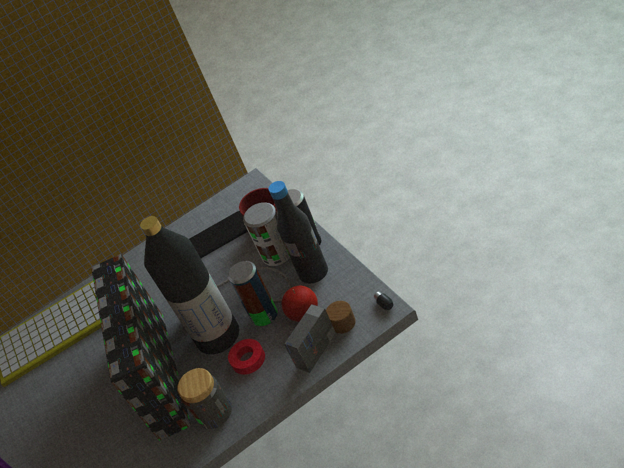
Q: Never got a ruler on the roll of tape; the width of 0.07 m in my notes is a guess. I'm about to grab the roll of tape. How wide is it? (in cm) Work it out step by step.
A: Distance from the camera: about 142.0 cm
Opposite edges: (231, 366), (261, 347)
Span in pixels = sqrt((261 - 231)^2 + (366 - 347)^2) = 36 px
Focal length: about 790 px
True span = distance from the camera * span in pixels / focal length = 142.0 * 36 / 790 = 6.5 cm
